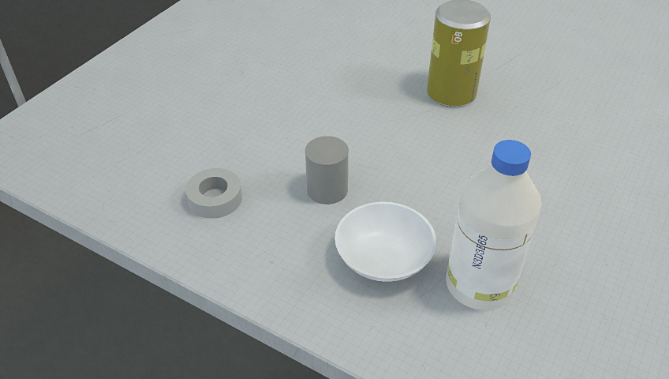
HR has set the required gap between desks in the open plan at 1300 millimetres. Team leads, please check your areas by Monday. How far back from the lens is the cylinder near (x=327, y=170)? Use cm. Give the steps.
Real size: about 4.4 cm
Edges: (306, 170), (347, 170)
Apparent size = 347 - 306 = 41 px
Focal length: about 670 px
Distance from the camera = focal length * real size / apparent size = 670 * 4.4 / 41 = 71.9 cm
